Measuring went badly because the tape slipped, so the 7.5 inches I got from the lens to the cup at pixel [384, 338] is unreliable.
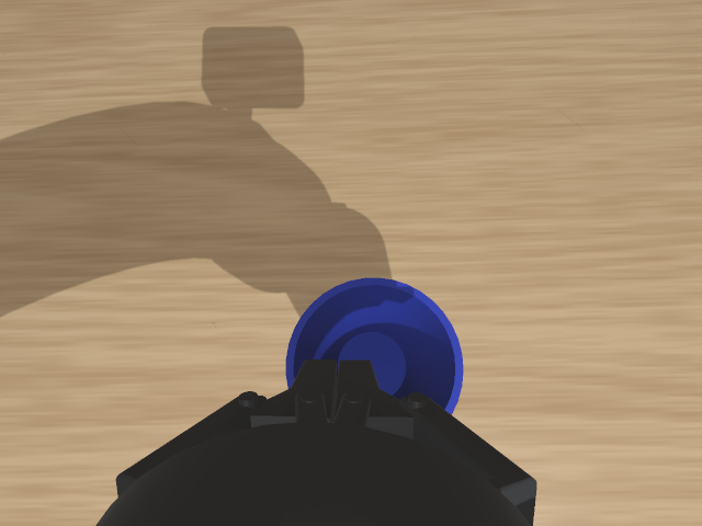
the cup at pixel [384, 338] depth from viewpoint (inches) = 10.4
